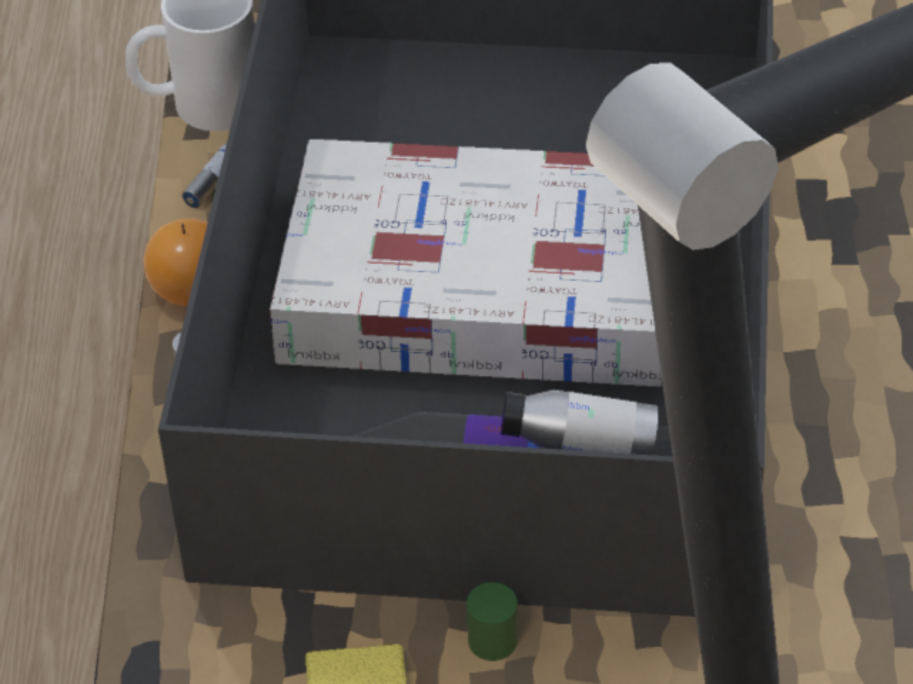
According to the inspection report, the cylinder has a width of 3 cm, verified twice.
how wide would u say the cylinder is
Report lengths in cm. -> 3 cm
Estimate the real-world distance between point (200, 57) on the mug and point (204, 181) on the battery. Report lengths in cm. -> I get 9 cm.
